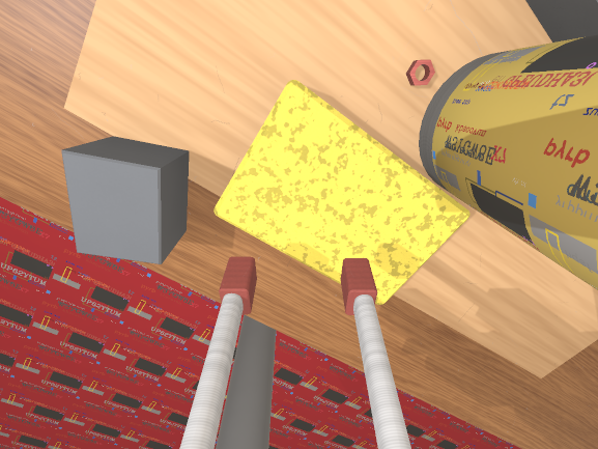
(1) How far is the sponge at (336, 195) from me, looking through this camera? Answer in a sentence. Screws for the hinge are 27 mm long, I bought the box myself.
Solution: It's about 125 mm away.
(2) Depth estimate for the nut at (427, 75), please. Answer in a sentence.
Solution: It's 125 mm away.
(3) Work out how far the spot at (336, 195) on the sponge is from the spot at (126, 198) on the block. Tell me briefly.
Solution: Close to 84 mm.
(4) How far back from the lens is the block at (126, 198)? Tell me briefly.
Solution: Around 113 mm.
